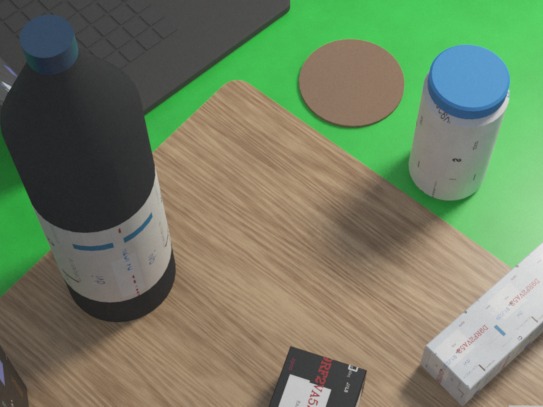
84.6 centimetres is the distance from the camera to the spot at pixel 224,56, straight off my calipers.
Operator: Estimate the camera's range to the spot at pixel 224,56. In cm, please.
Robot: 84.6
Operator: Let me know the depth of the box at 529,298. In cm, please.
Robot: 71.2
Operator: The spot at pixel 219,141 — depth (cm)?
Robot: 81.3
